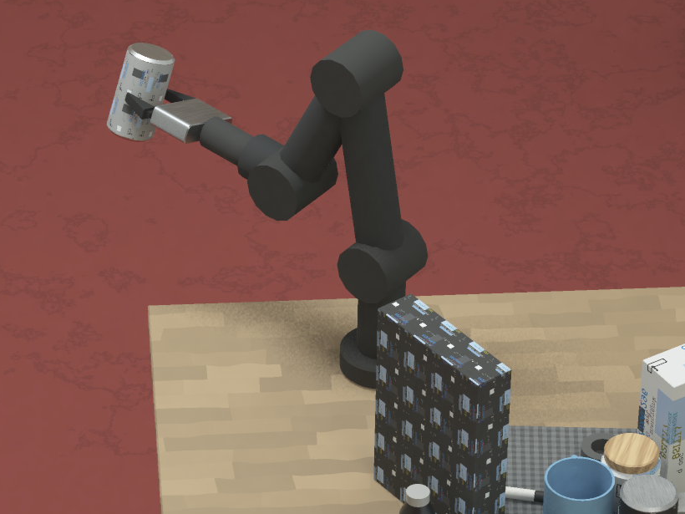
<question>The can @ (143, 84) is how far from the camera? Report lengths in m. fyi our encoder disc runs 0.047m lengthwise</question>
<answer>5.42</answer>
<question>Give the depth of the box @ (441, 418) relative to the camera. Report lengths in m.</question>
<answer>5.03</answer>
